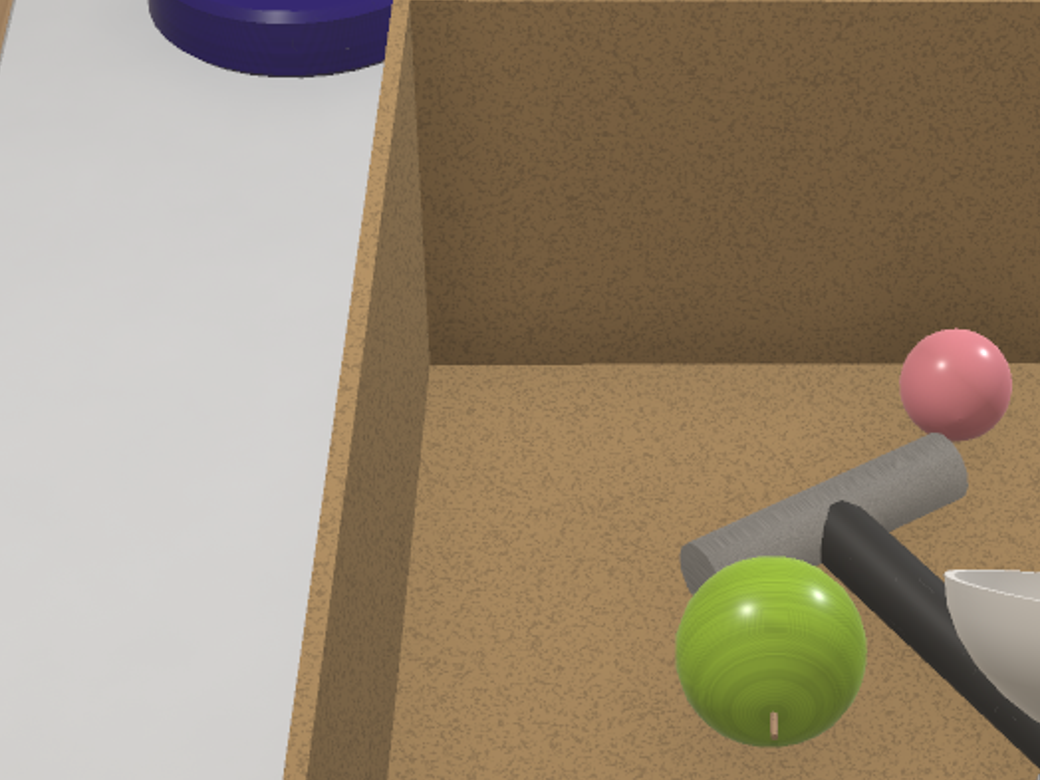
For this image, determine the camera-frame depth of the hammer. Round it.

105cm.

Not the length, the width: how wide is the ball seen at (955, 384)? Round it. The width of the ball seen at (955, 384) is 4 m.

Roughly 4cm. The 4 m figure must have the wrong number or unit.

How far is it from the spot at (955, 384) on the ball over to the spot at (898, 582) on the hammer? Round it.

10cm.

